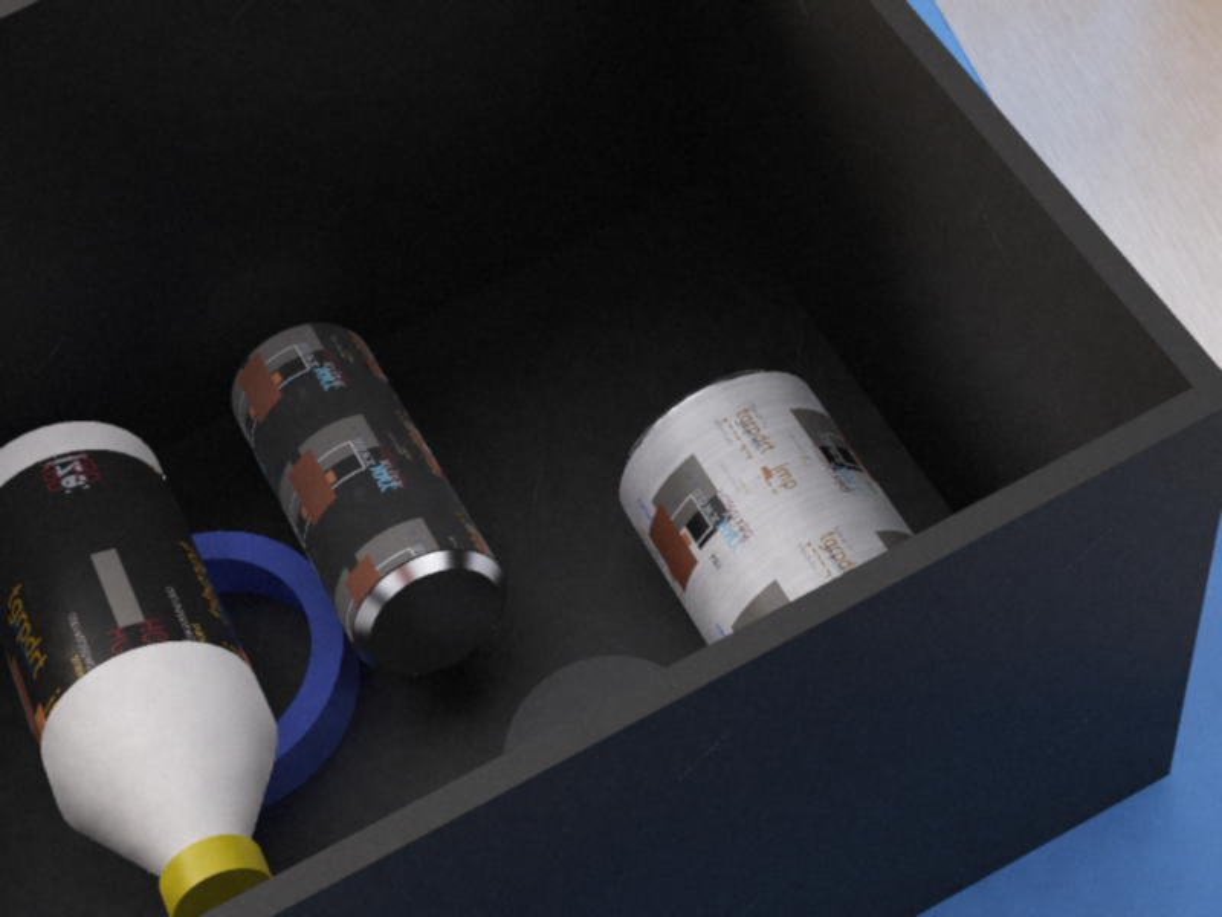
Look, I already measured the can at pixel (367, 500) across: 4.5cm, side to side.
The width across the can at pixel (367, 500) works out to 4.5cm.
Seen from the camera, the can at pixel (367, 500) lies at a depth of 61.9cm.
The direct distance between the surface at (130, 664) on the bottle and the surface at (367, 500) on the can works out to 8.9cm.
